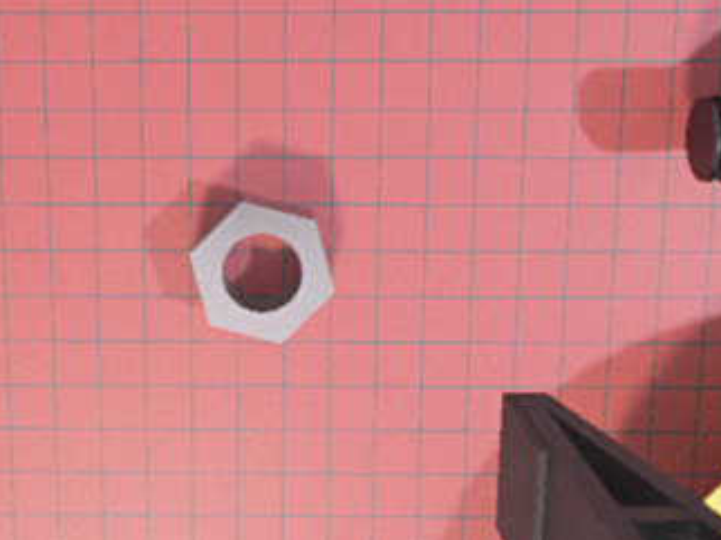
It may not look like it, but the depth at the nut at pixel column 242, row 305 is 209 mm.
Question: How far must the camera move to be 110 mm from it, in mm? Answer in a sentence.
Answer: That would be 99 mm.

